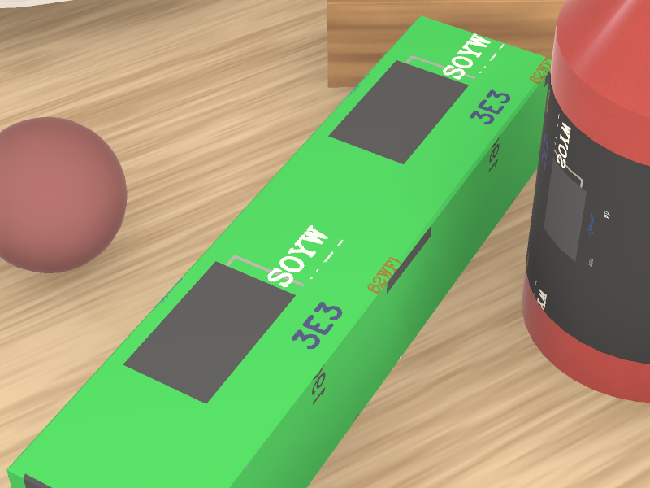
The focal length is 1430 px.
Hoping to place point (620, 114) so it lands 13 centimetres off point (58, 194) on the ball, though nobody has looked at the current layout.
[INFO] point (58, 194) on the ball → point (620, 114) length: 15 centimetres.
